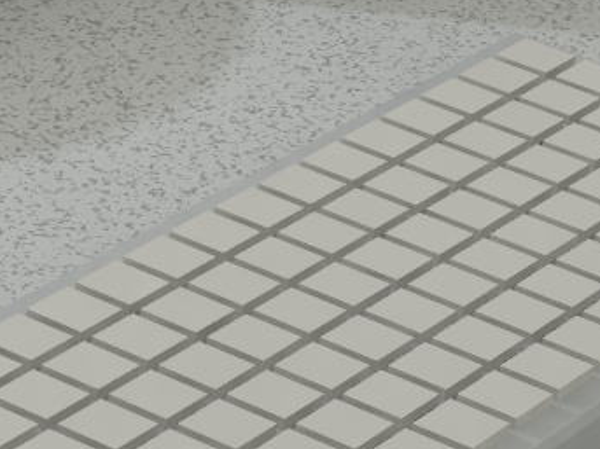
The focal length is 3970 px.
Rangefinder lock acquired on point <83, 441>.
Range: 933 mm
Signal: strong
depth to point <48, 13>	1195 mm
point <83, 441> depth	933 mm
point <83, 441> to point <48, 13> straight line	287 mm
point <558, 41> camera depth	1218 mm
